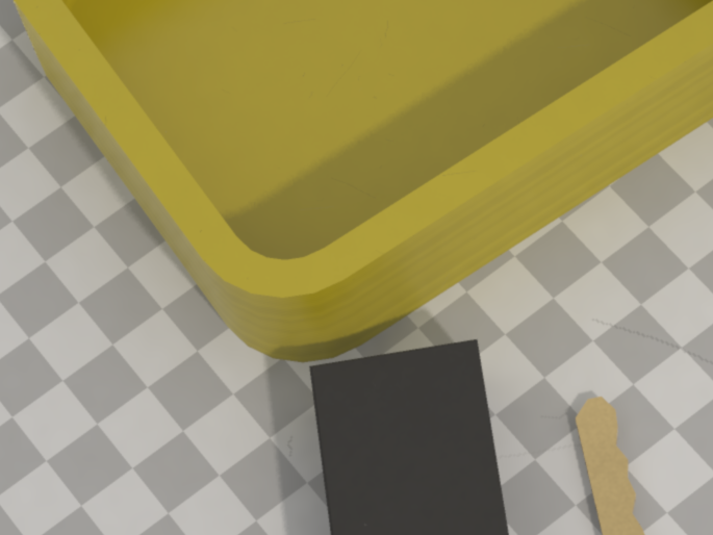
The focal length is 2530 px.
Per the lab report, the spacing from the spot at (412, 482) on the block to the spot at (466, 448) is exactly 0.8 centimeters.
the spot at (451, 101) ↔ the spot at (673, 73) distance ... 3.5 centimeters
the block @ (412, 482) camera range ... 31.2 centimeters
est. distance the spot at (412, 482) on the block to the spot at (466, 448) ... 0.8 centimeters
